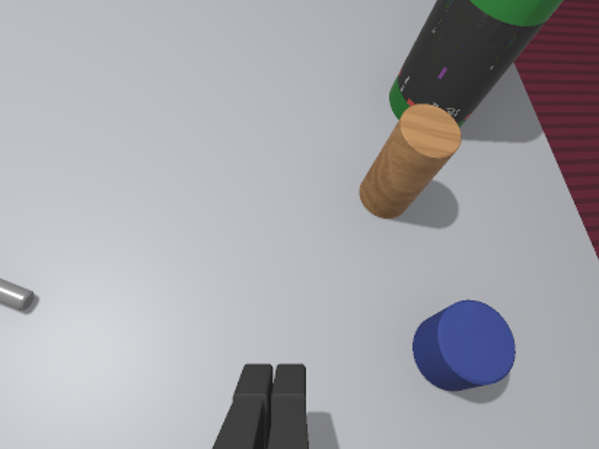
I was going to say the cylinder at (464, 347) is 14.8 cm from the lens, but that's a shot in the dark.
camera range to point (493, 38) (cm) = 21.5
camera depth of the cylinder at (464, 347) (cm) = 19.6
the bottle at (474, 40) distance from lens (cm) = 21.9
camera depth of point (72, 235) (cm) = 21.6
